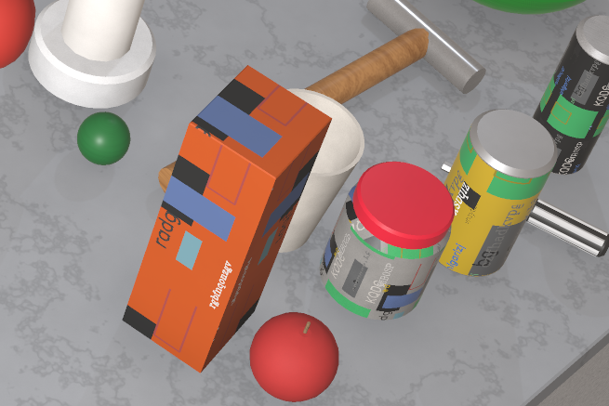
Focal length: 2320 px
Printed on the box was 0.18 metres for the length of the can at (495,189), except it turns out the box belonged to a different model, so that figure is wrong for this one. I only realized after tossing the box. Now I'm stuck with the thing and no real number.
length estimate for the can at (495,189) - 0.13 metres.
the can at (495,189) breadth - 0.06 metres.
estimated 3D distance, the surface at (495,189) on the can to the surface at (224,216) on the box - 0.25 metres.
